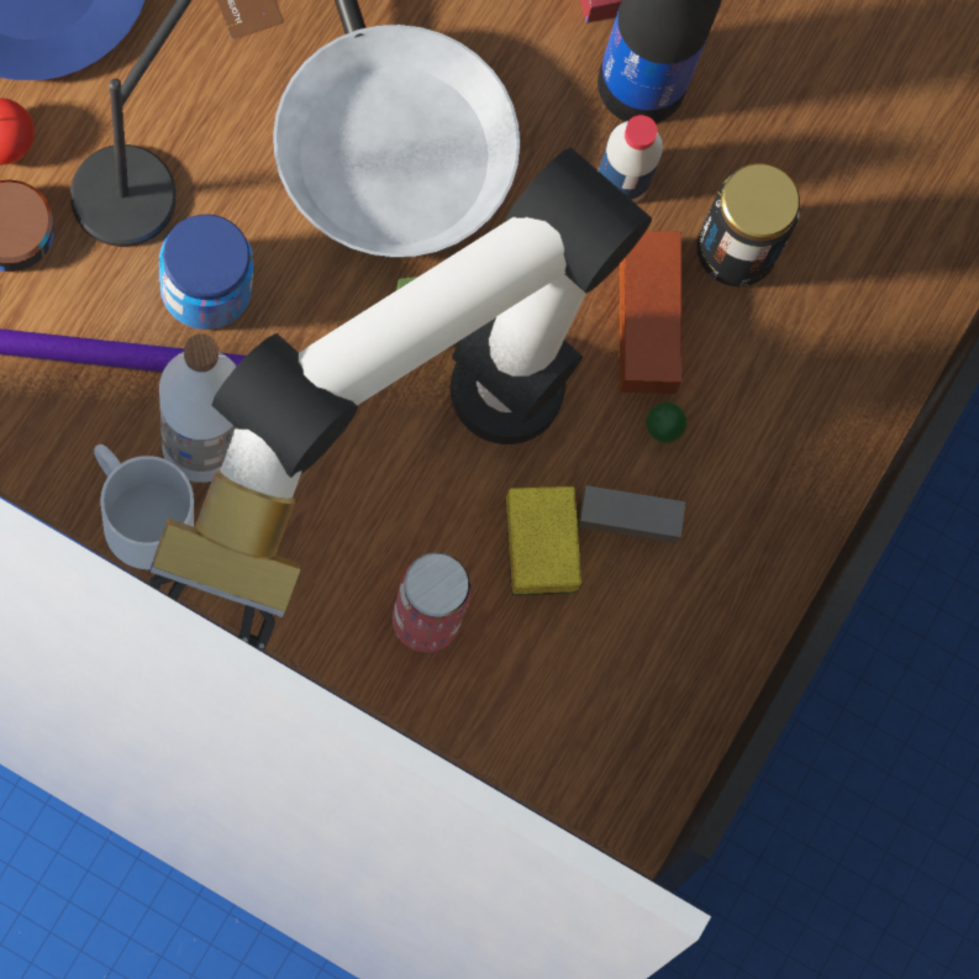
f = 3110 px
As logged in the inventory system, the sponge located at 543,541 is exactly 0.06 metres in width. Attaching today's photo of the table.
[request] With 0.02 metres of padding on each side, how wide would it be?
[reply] 0.1 metres
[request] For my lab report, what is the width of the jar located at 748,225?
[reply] 0.07 metres
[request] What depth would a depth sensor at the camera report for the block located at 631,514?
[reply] 2.76 metres
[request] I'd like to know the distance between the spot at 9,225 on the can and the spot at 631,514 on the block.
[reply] 0.61 metres
